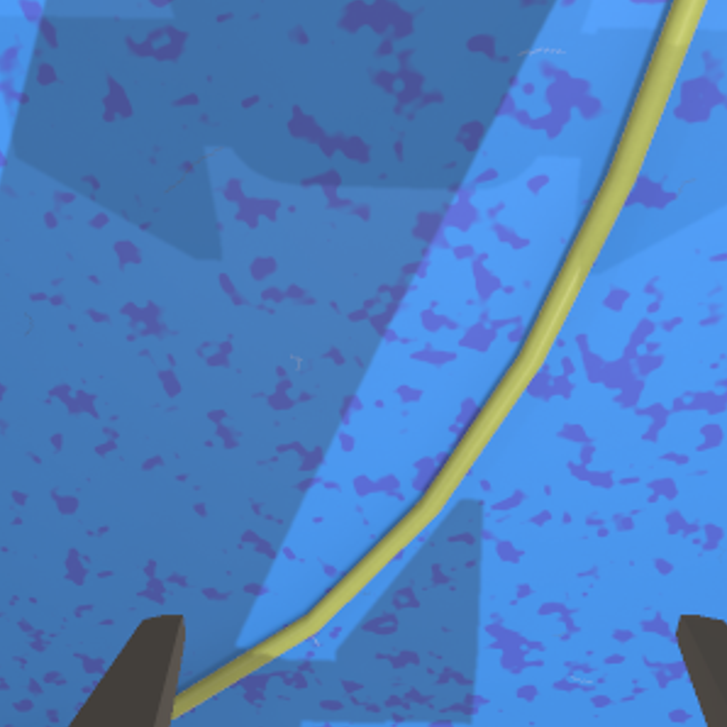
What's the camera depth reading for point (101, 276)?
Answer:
Somewhere near 15.9 cm.
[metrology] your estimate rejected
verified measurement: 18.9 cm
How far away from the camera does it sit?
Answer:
The answer is 18.9 cm.
